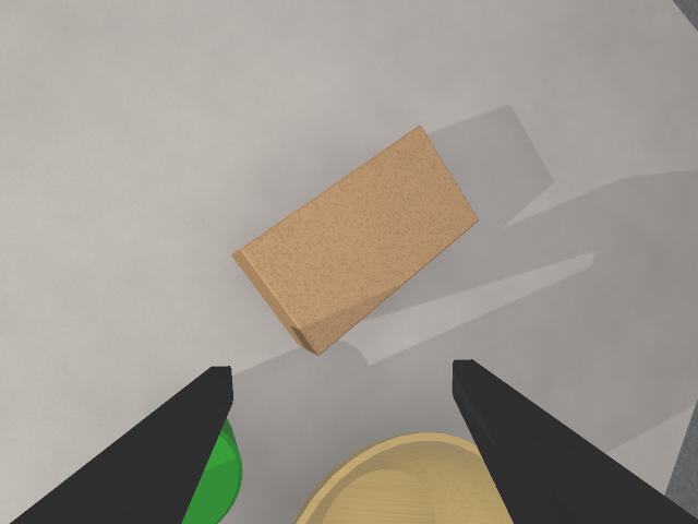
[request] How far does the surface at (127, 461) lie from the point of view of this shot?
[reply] 3.4 inches.
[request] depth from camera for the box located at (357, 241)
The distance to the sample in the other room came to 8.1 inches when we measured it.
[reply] 6.2 inches.
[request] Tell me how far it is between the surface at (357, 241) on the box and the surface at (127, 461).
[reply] 3.9 inches.
